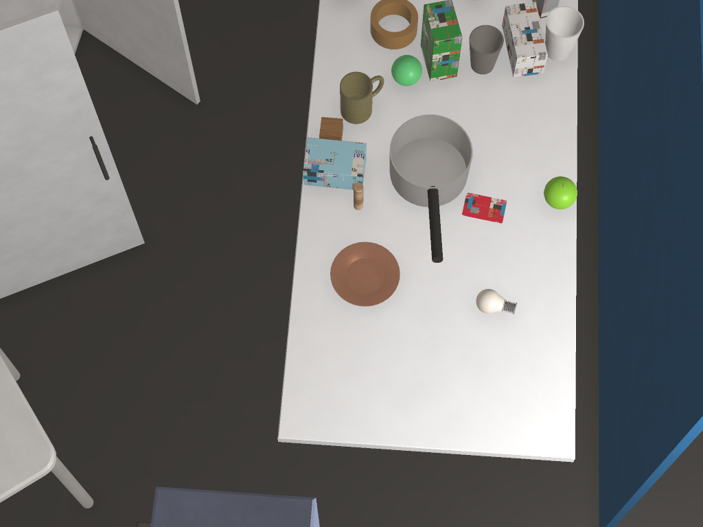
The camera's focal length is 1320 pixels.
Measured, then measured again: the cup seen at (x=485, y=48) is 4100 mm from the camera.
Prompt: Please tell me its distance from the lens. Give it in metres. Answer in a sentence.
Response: The depth is 4.1 m.

